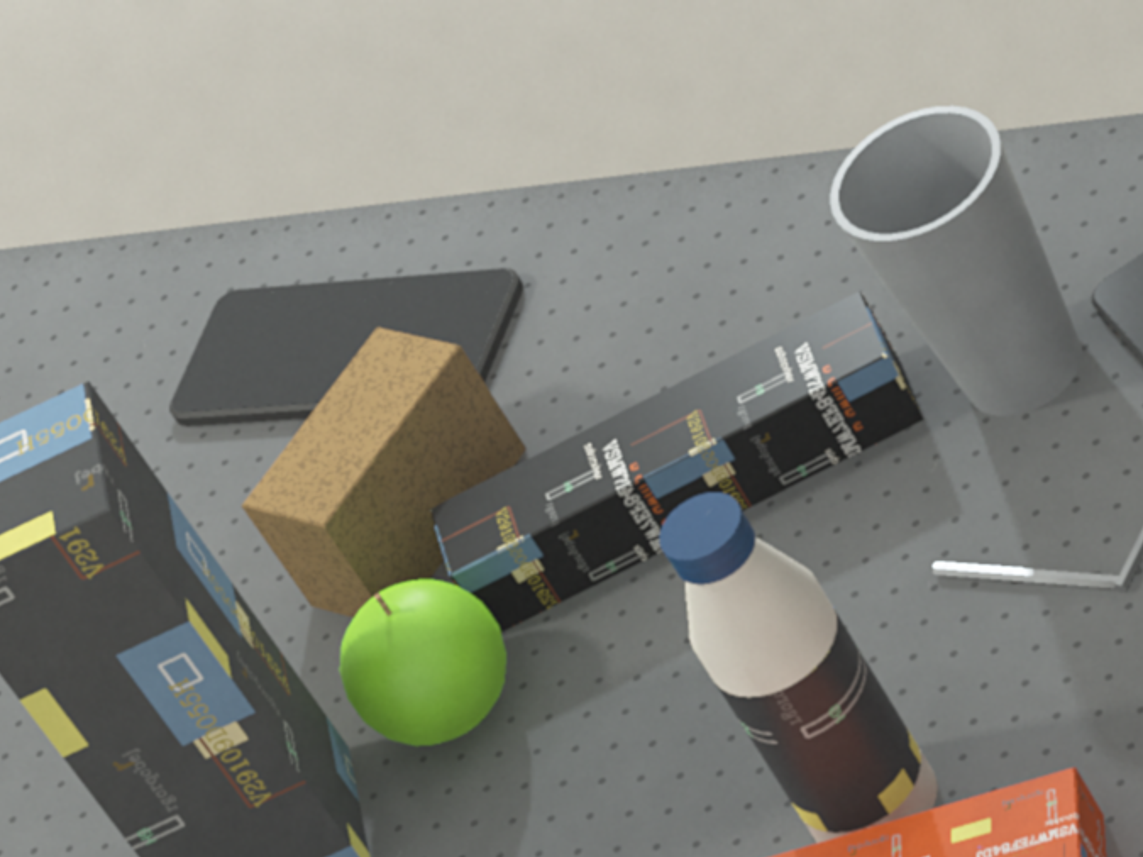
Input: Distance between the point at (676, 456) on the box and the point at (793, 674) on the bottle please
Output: I'd say 0.21 metres.
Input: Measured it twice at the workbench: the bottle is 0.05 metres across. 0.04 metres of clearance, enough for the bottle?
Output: No
